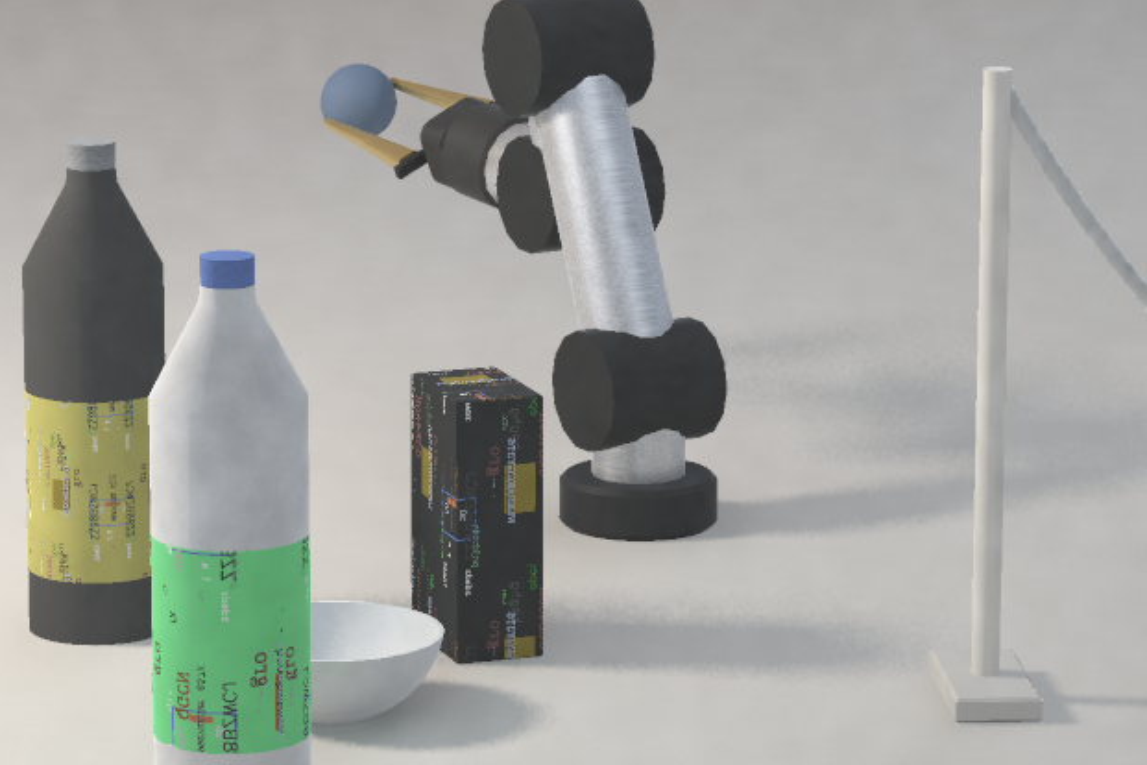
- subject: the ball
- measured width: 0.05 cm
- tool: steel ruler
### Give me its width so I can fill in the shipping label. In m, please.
I think there's been a mix-up: it looks like 0.05 m, not 0.05 cm.

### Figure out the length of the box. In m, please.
0.18 m

